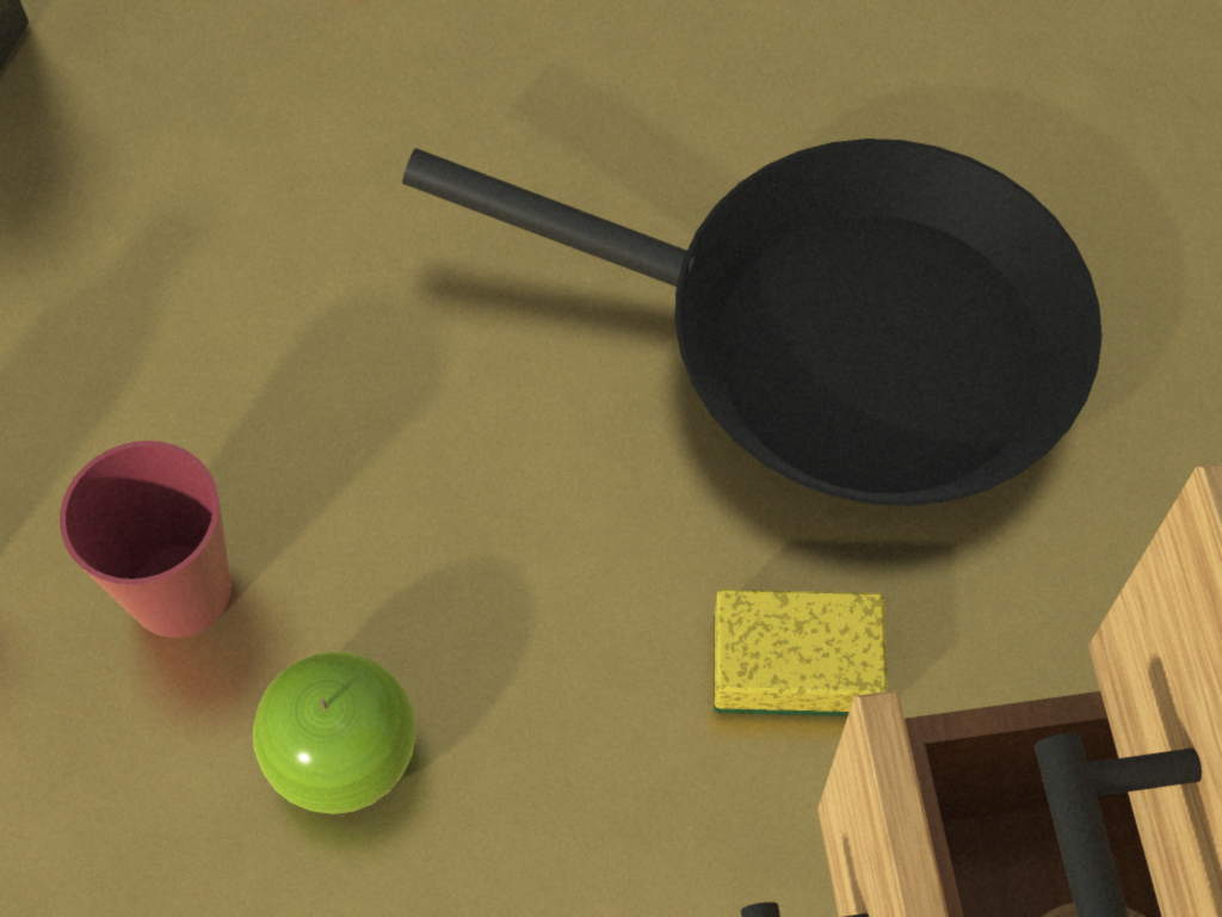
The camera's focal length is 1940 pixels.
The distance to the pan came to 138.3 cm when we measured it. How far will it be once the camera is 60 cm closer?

78.3 cm

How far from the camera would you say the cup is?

128.2 cm

